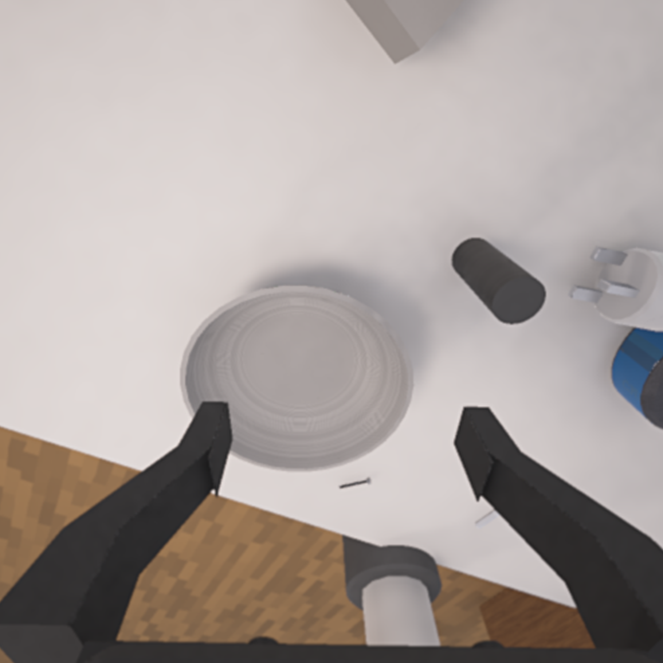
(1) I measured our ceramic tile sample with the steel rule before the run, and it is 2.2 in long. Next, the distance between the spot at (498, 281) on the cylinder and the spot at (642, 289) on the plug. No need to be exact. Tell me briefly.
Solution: Close to 3 in.
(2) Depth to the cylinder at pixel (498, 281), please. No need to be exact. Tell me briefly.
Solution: Looks like 7 in.
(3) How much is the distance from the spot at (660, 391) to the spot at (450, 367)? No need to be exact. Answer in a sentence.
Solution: It's about 4 in.
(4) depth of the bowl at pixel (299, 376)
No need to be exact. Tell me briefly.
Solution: 10 in.
